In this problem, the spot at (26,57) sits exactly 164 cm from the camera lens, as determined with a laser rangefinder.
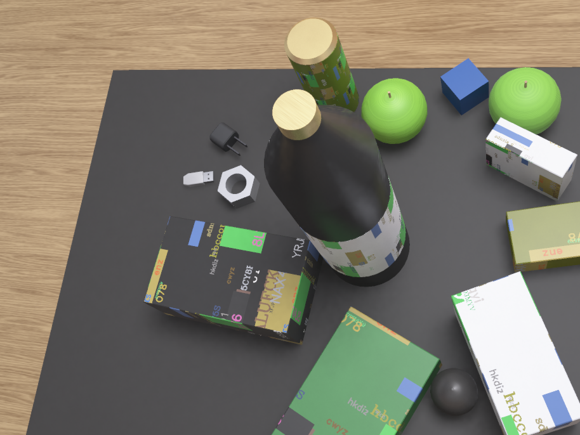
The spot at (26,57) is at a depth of 164 cm.
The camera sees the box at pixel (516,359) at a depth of 55 cm.
